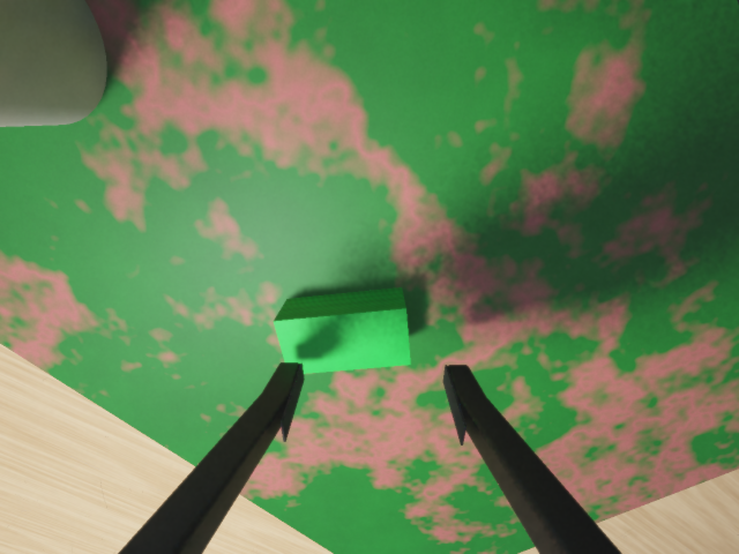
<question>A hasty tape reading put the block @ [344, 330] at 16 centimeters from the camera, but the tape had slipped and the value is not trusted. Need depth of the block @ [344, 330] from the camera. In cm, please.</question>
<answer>12.9 centimetres.</answer>
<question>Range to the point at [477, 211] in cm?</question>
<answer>12.9 centimetres.</answer>
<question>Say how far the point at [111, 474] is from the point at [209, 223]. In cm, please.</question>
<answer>20.9 centimetres.</answer>
